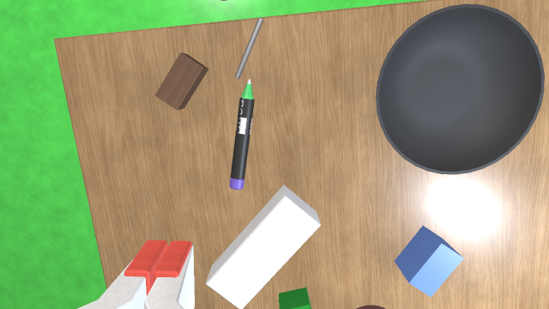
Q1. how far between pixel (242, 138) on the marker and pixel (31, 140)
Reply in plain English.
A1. About 49.2 inches.

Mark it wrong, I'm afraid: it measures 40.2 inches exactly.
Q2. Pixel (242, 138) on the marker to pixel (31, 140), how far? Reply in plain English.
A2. It's 40.2 inches, as stated.

